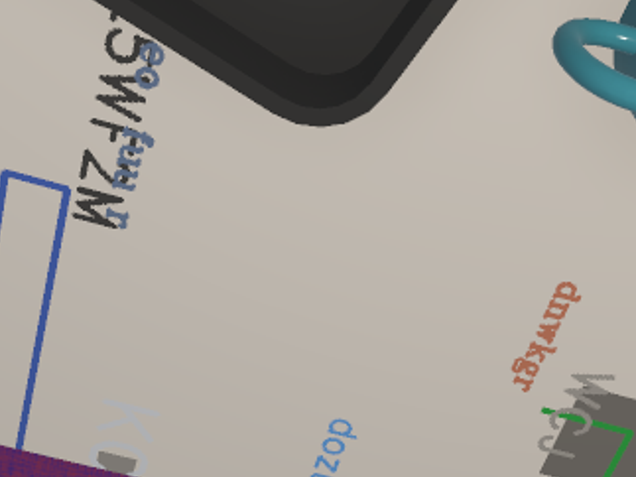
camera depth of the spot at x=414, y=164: 423 mm.
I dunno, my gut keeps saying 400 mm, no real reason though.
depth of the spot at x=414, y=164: 423 mm.
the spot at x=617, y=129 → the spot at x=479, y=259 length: 84 mm.
